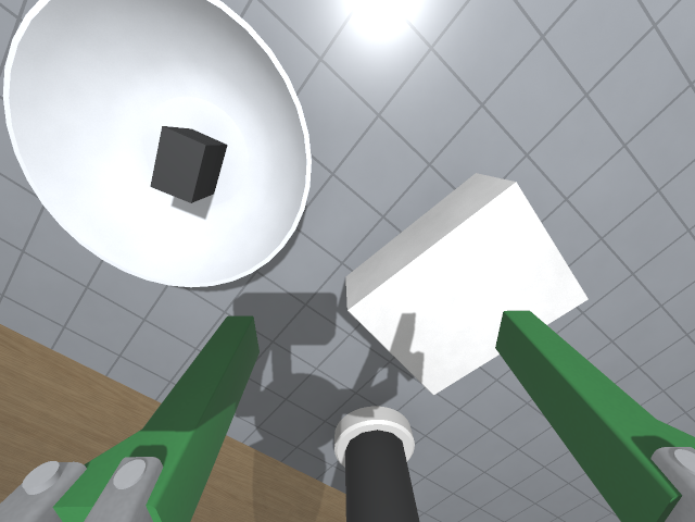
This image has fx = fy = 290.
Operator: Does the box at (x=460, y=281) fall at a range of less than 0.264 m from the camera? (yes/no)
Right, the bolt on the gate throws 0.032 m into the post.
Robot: yes
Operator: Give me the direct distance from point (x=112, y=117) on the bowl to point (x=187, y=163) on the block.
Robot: 0.075 m
